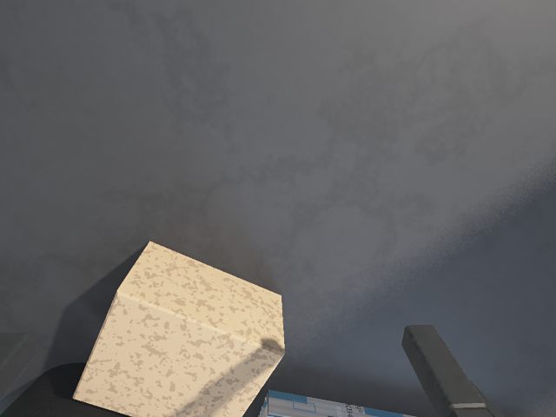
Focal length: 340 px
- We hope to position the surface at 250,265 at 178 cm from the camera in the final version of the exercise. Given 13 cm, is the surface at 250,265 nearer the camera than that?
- nope
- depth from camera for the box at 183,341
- Its depth is about 13 cm.
